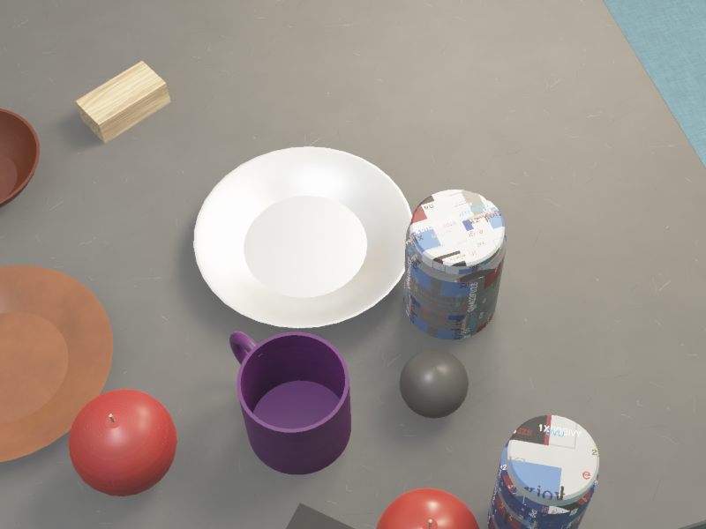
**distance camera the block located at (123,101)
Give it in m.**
1.073 m

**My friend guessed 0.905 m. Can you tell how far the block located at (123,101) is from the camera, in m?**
1.073 m

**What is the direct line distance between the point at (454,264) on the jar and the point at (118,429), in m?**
0.287 m

